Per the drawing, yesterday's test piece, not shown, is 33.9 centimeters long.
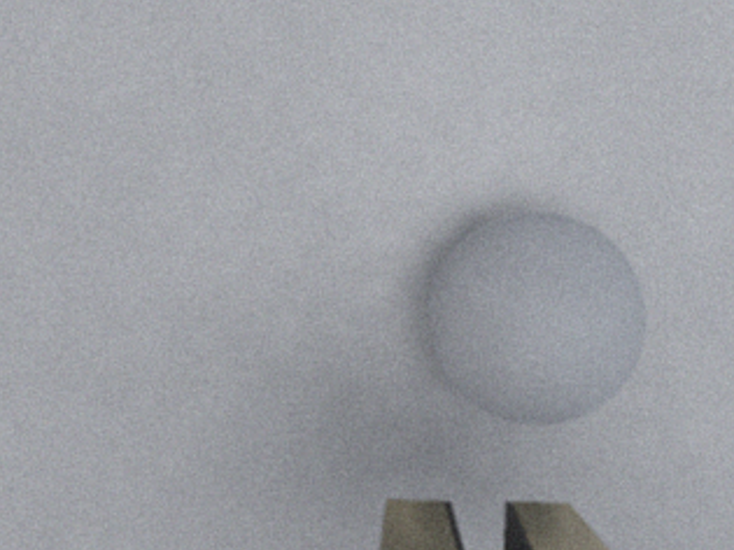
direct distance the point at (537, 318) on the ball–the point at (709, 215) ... 6.3 centimeters
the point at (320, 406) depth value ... 22.3 centimeters
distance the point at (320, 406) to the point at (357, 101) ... 6.9 centimeters
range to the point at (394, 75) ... 21.3 centimeters
